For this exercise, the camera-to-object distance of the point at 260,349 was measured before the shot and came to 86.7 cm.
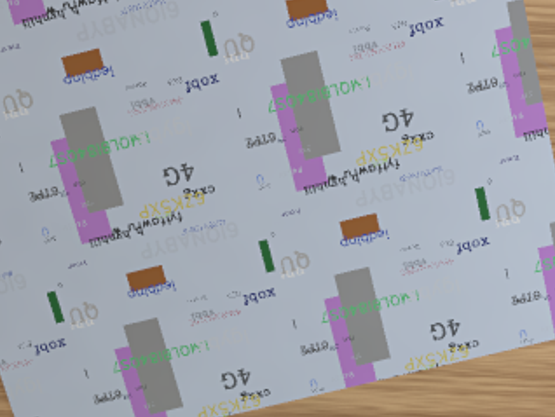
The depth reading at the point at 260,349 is 86.7 cm.
